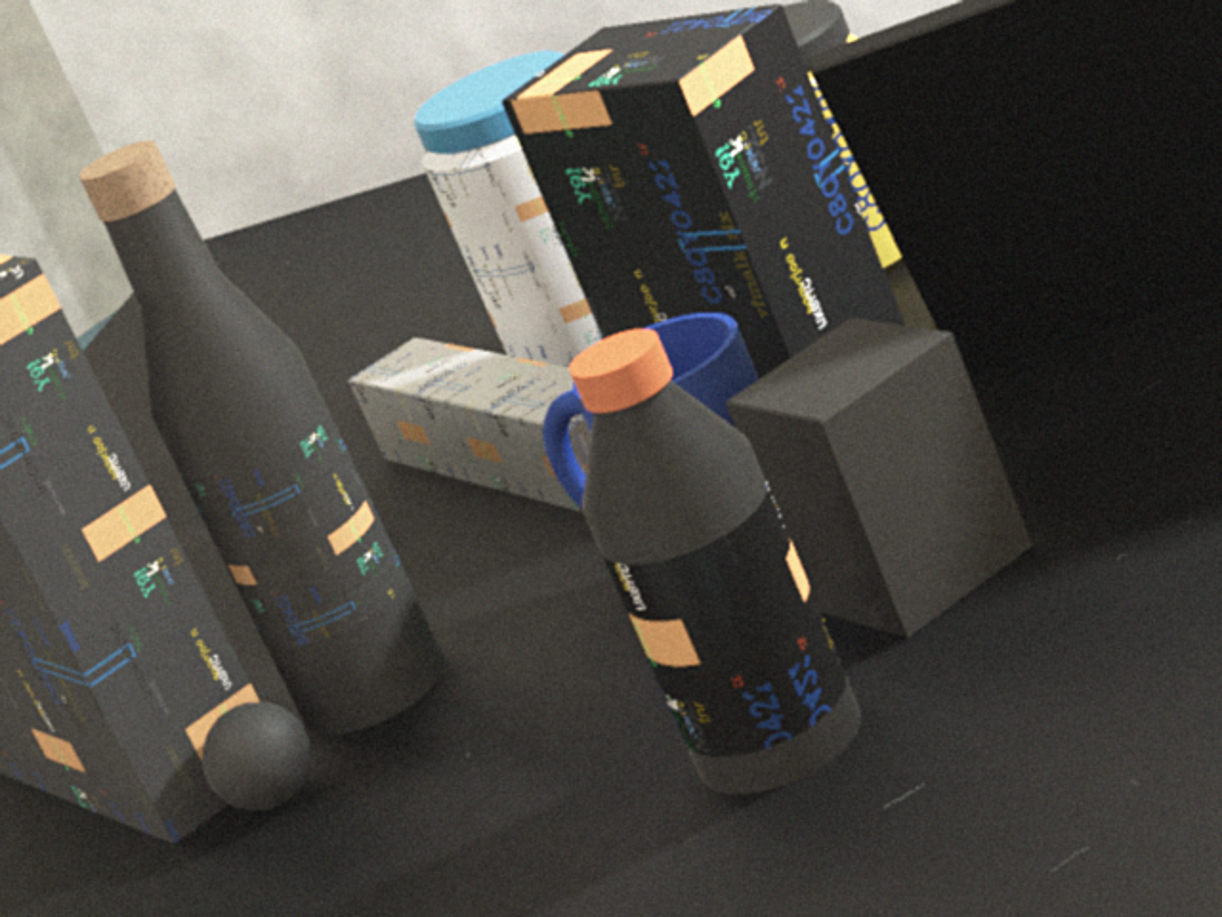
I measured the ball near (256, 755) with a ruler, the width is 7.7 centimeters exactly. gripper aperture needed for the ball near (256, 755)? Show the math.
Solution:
Physical size = 7.7 cm (given)
So the width is 7.7 cm.
